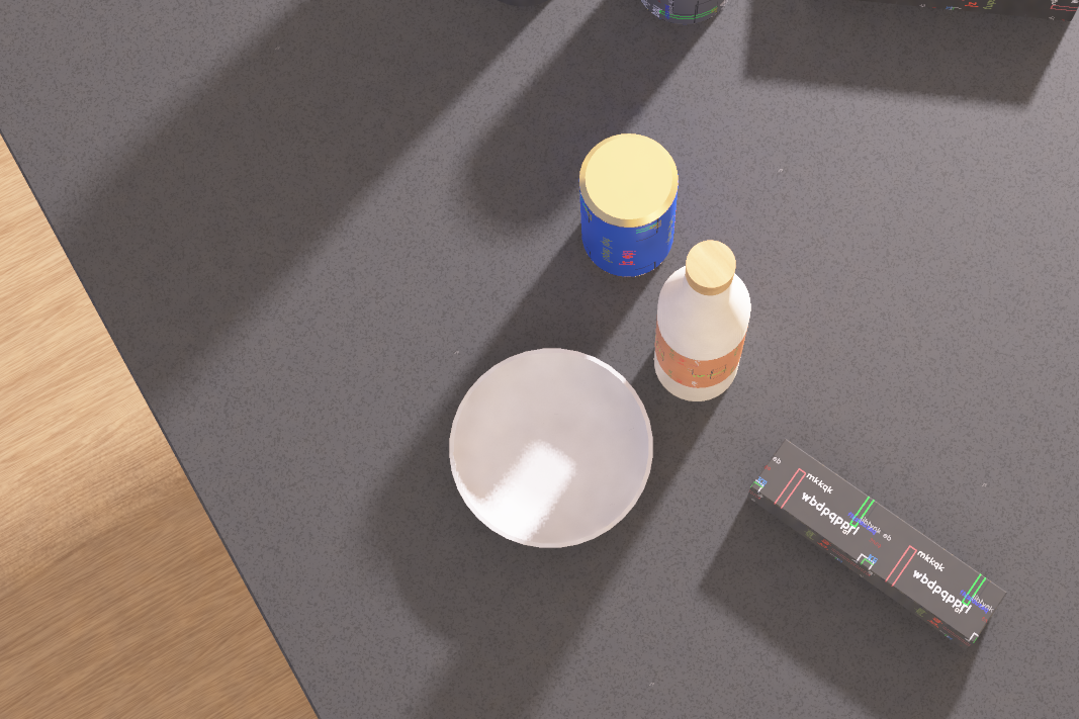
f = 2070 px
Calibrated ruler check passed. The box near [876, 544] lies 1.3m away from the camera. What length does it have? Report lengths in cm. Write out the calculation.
Depth = 130.0 cm (as stated)
Edges: (765, 467), (987, 621)
Size in the image = sqrt((987 - 765)^2 + (621 - 467)^2) = 270 px
Real size = depth * size in the image / focal length = 130.0 * 270 / 2070 = 17.0 cm
